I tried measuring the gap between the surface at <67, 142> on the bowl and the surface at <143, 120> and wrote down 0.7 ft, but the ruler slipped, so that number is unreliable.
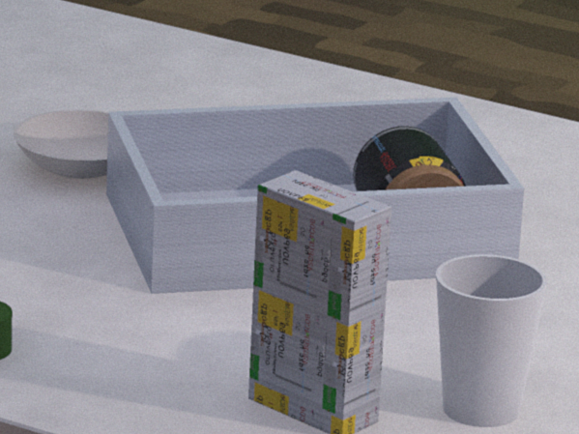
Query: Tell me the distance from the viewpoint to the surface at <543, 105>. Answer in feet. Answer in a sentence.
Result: Seen from the camera, the surface at <543, 105> lies at a depth of 16.3 ft.
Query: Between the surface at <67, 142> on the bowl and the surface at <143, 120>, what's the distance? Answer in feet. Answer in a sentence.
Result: The 3D distance between the surface at <67, 142> on the bowl and the surface at <143, 120> comes to 0.4 ft.
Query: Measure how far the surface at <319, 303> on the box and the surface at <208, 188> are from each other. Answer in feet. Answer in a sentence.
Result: From the surface at <319, 303> on the box to the surface at <208, 188> it is 1.5 ft.
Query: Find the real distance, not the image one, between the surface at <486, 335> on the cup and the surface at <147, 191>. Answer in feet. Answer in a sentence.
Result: Measured in 3D, the distance from the surface at <486, 335> on the cup to the surface at <147, 191> is 1.2 ft.
